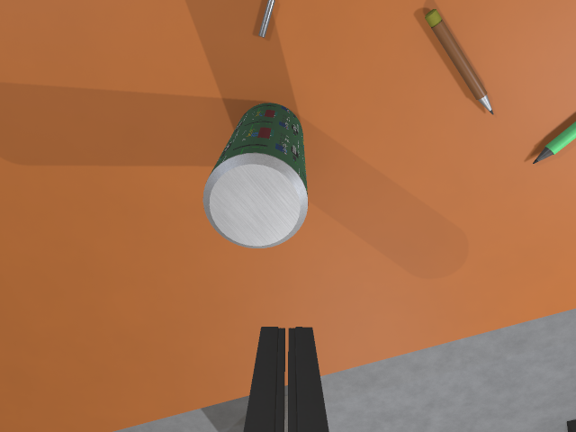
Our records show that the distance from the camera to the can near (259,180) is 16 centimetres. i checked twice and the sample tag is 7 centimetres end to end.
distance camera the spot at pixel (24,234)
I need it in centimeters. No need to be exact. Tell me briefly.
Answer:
The camera is 31 centimetres from the spot at pixel (24,234).
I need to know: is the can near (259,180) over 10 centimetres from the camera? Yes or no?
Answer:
Yes
